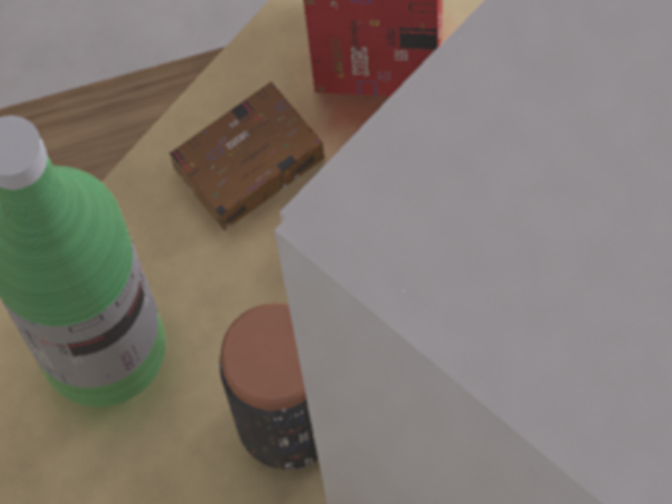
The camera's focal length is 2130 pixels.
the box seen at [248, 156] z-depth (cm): 128
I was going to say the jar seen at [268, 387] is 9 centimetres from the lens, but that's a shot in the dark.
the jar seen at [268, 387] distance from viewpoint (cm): 112
